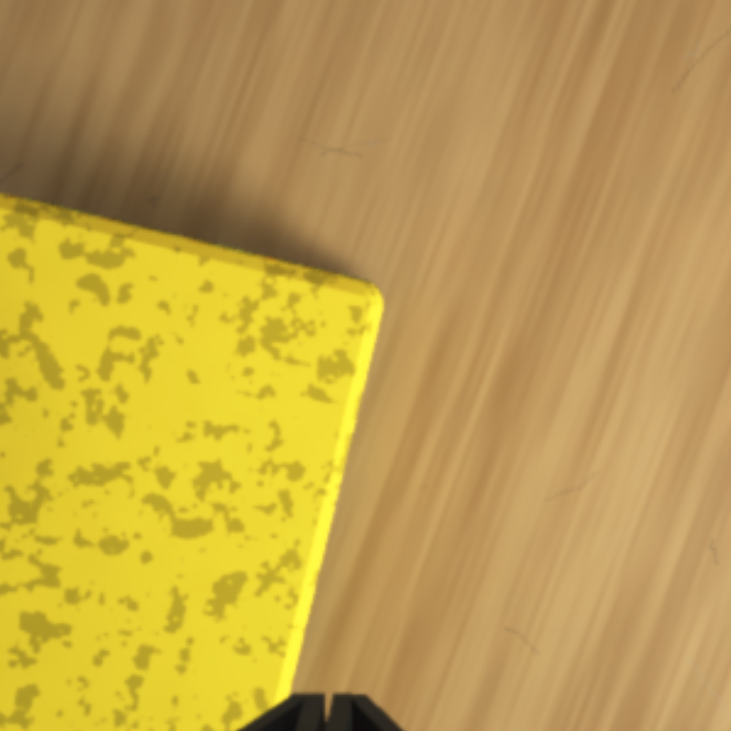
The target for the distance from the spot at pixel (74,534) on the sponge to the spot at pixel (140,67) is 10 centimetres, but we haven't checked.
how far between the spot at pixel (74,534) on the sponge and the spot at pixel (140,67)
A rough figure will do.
About 9 centimetres

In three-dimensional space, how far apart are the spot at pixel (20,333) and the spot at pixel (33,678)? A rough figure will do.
About 6 centimetres

